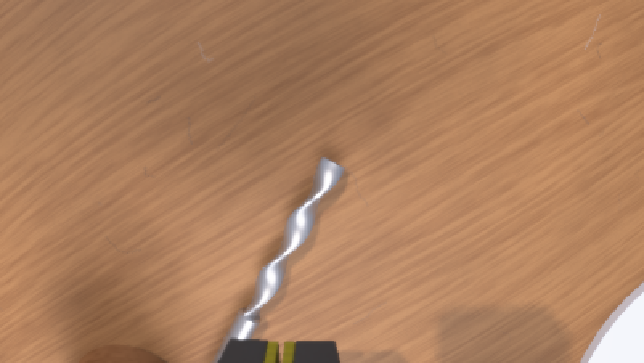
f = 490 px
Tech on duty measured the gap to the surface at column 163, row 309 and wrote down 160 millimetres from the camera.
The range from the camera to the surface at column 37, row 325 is 156 millimetres.
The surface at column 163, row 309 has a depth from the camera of 160 millimetres.
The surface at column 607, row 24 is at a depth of 154 millimetres.
